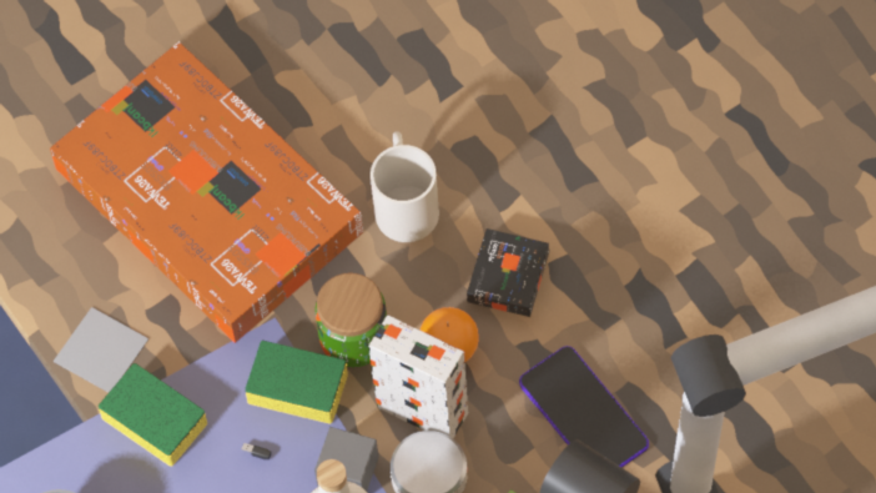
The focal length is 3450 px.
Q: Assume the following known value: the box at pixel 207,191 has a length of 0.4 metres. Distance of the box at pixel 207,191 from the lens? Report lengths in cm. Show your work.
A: Actual span = 40.0 cm (your figure)
Endpoints: (112, 97), (303, 283)
Apparent span = √((303 − 112)² + (283 − 97)²) = 267 px
Depth = focal length × actual span / apparent span = 3450 × 40.0 / 267 = 516.9 cm
